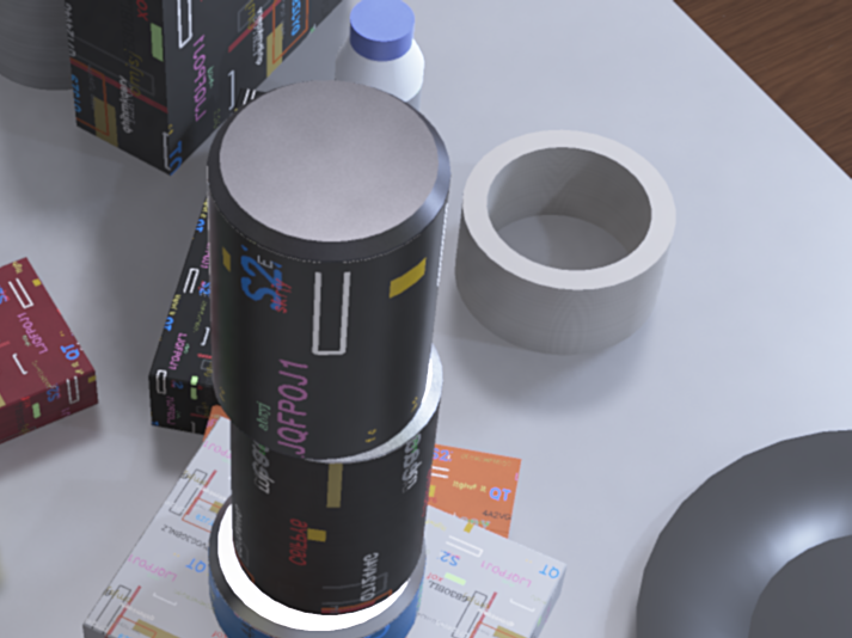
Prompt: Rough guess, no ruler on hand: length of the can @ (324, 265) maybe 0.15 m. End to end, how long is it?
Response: Around 0.126 m.

